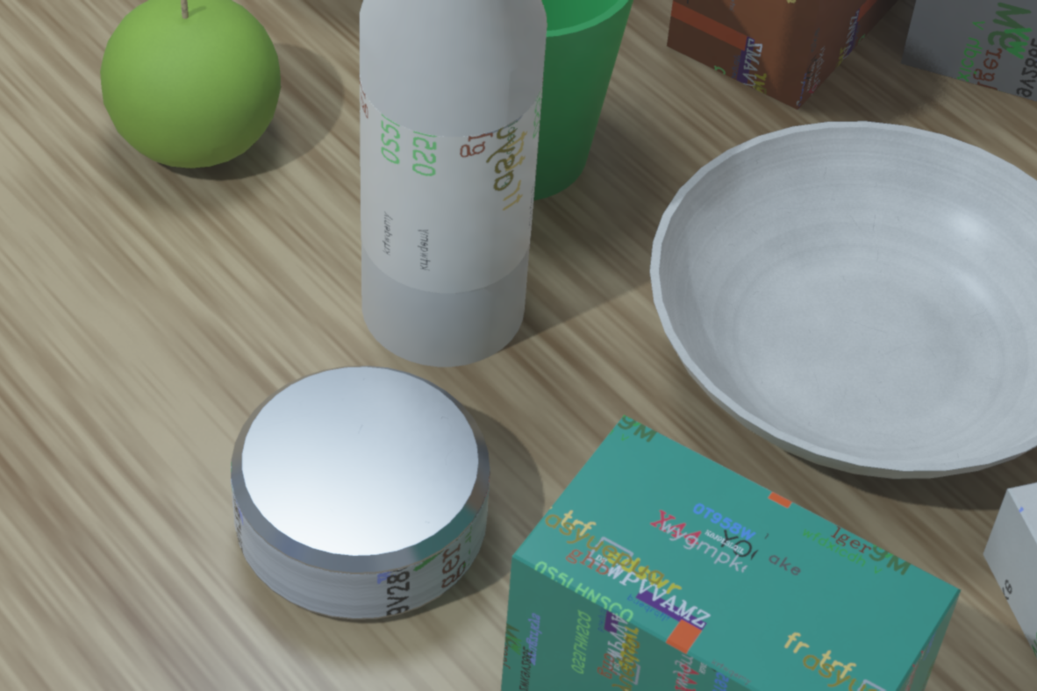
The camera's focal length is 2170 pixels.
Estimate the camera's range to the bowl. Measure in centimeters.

Around 79.9 centimetres.

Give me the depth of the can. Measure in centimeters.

Around 69.9 centimetres.

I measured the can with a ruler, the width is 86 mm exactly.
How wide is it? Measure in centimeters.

8.6 centimetres.

